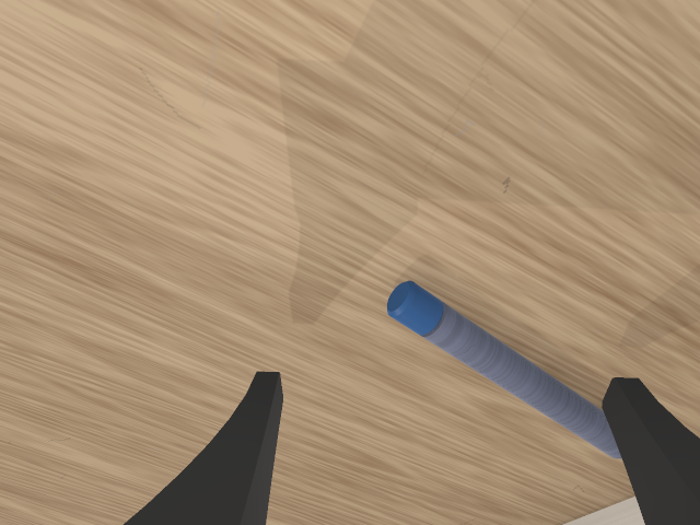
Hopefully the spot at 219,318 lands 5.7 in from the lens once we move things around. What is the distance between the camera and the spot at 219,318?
approximately 5.6 in
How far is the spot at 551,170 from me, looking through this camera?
approximately 4.2 in
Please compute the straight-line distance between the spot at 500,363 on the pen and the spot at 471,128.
approximately 2.5 in
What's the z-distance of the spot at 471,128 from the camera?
approximately 4 in
